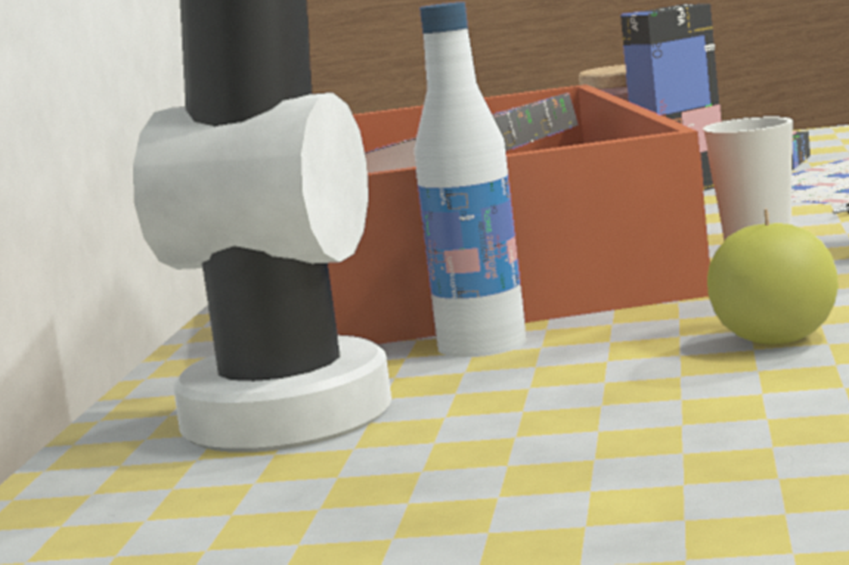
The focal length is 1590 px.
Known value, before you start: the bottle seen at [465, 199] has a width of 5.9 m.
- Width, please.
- Roughly 5.9 centimeters. The 5.9 m figure must have the wrong number or unit.
